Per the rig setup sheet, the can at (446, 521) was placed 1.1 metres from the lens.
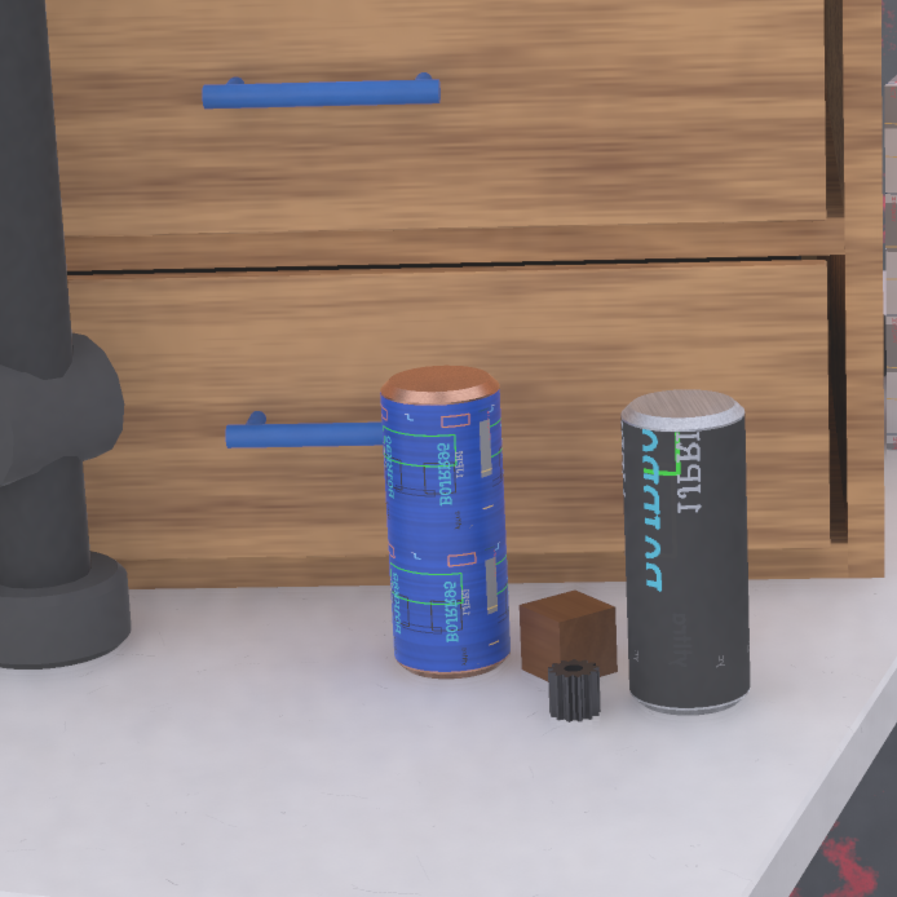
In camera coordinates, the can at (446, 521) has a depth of 1.1 metres.
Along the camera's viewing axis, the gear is 1.1 metres out.
